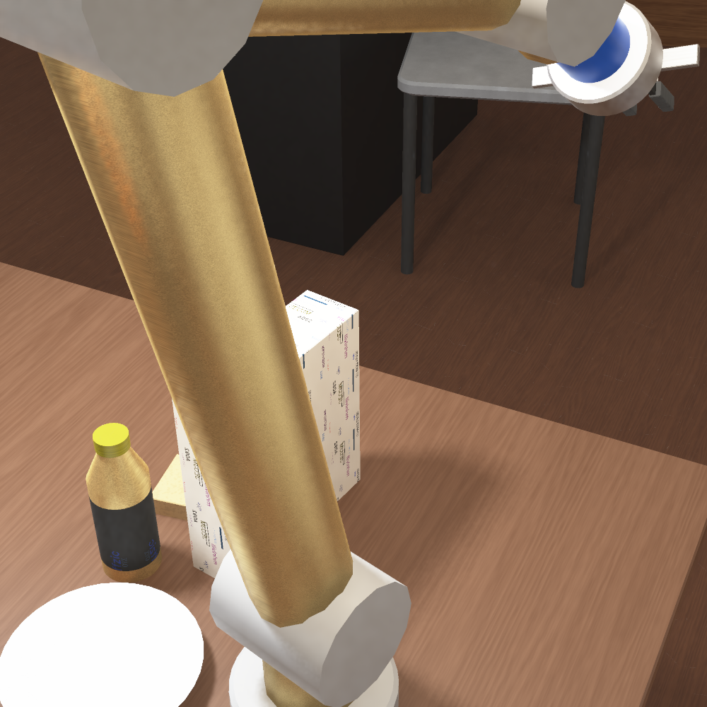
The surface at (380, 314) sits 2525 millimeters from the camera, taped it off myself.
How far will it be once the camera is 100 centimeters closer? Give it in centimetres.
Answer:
152.5 centimeters
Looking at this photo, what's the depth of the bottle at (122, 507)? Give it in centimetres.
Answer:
Approx. 100 centimeters
